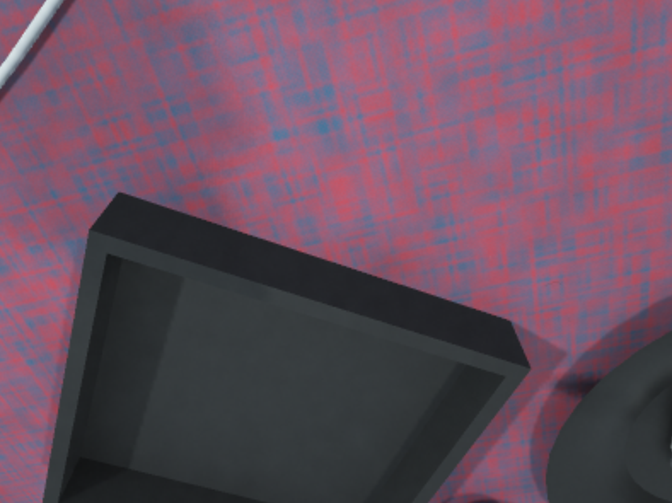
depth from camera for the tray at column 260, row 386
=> ~276 millimetres
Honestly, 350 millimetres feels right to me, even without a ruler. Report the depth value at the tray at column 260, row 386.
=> ~276 millimetres
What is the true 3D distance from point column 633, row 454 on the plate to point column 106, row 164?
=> ~298 millimetres
